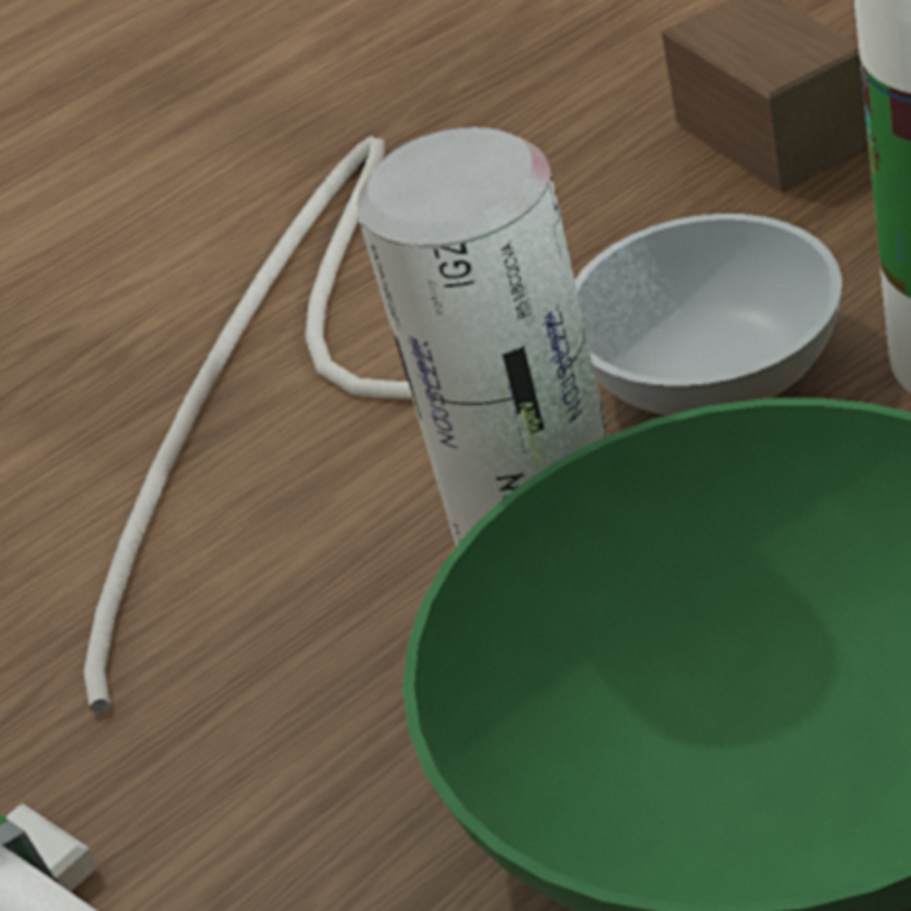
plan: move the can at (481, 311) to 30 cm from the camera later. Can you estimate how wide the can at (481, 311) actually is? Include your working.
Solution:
Depth ≈ 58.1 cm
Edges: (400, 352), (578, 299)
Apparent span = sqrt((578 - 400)^2 + (352 - 299)^2) = 186 px
Focal length ≈ 2110 px
Actual span = depth * apparent span / focal length = 58.1 * 186 / 2110 = 5.1 cm
